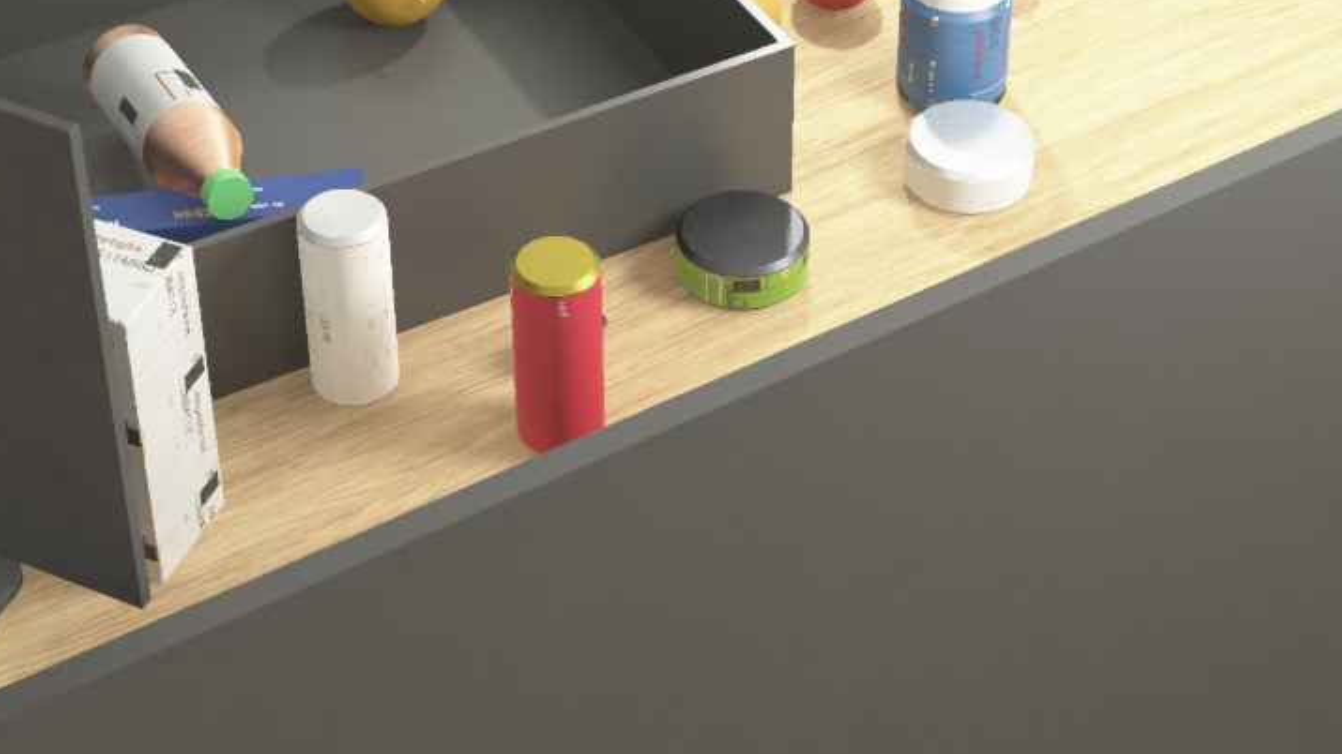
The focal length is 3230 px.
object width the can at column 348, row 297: 0.05 m
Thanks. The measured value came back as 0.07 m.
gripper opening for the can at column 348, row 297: 0.07 m
